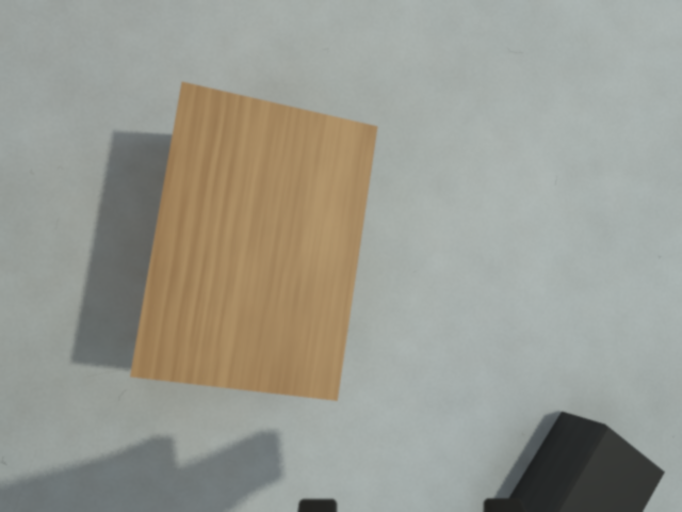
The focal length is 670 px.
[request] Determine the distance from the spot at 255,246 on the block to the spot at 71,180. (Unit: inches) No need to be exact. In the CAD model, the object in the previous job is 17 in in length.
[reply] 3 in
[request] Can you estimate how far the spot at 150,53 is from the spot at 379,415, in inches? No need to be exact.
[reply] 5 in
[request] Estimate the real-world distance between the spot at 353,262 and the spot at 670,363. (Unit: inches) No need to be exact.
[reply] 6 in
